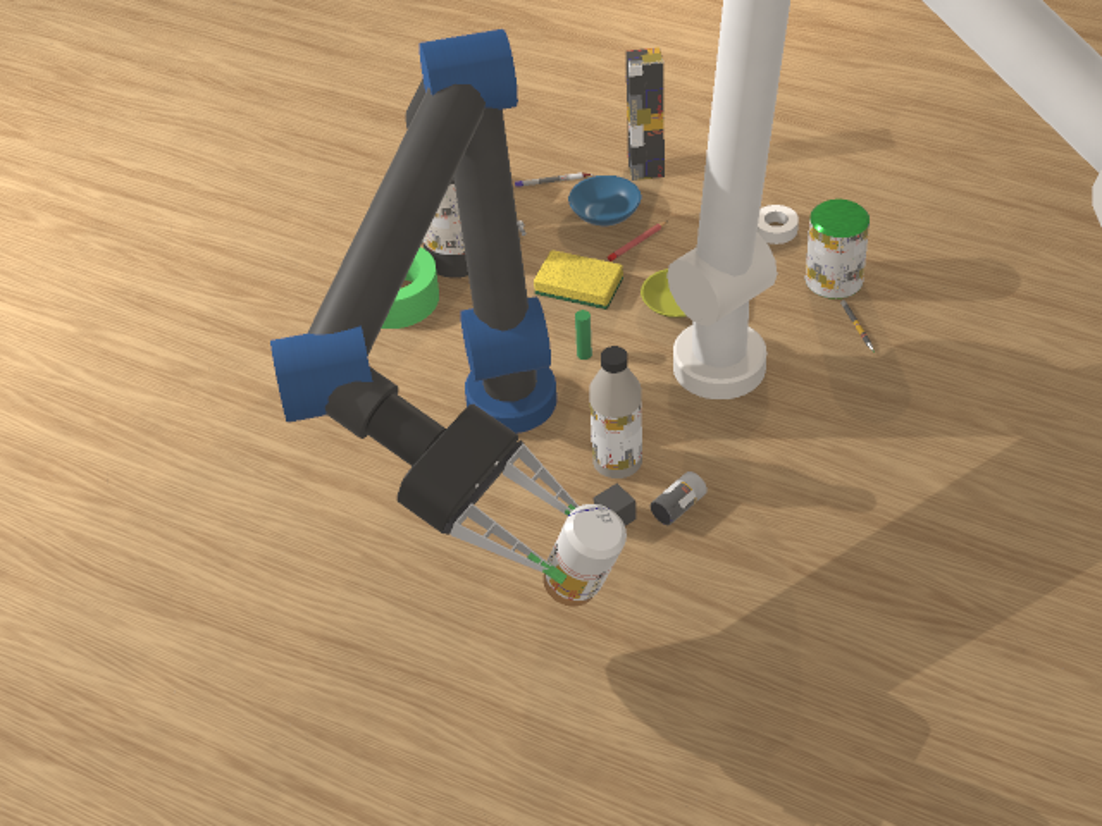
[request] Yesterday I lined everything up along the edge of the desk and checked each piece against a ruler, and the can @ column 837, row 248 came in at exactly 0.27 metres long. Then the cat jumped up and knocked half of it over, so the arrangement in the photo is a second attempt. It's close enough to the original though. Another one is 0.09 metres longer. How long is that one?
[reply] 0.36 metres
